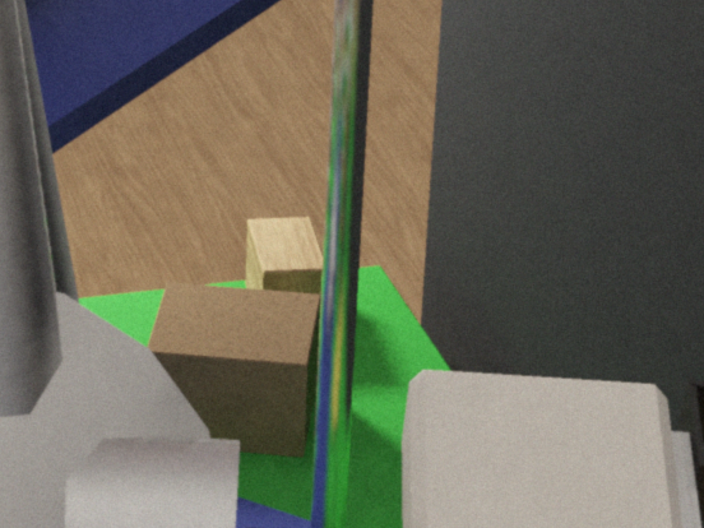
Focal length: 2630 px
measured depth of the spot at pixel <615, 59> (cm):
124.6
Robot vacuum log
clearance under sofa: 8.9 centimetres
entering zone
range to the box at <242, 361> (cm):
131.5
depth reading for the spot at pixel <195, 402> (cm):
132.9
